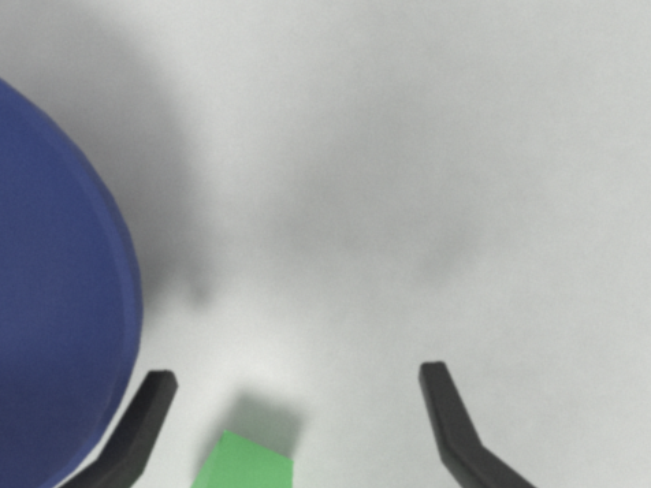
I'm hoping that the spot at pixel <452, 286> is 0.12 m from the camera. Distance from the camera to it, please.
About 0.14 m.
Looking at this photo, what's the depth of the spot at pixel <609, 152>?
About 0.14 m.
